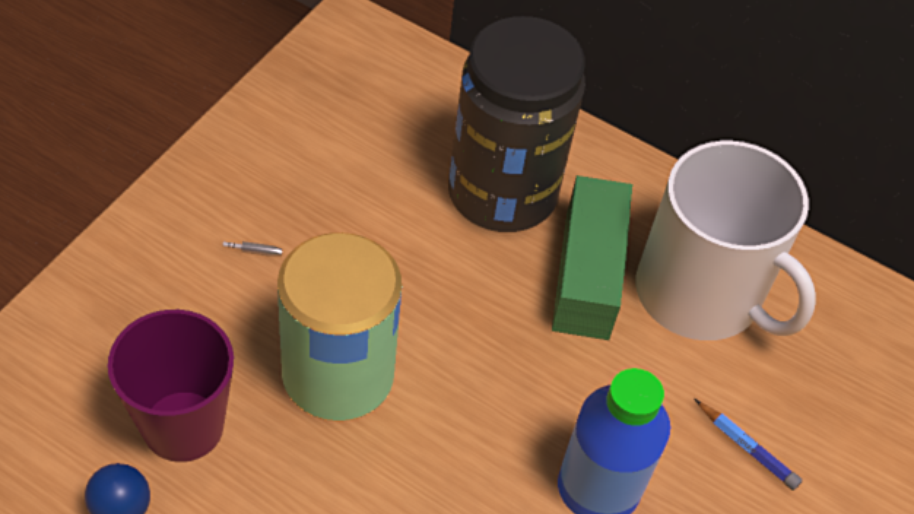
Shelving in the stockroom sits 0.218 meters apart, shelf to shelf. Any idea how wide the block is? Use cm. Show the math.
Depth ≈ 87.5 cm
Opposite edges: (563, 254), (623, 261)
Size in the image = √((623 - 563)² + (261 - 254)²) = 60 px
Focal length ≈ 1320 px
Real size = depth · size in the image / focal length = 87.5 · 60 / 1320 = 4.0 cm
